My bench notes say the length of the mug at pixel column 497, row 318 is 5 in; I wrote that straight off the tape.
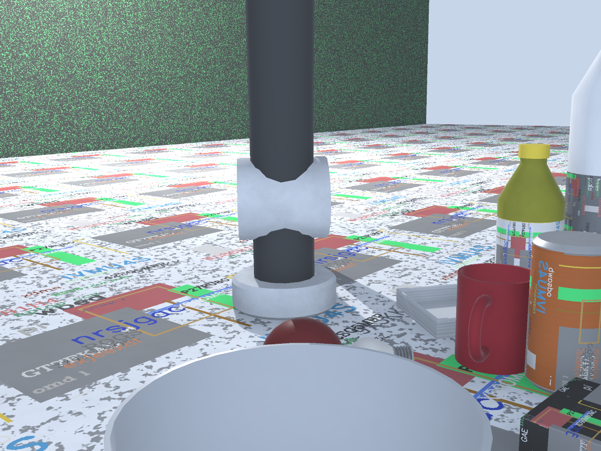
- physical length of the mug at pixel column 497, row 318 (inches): 5
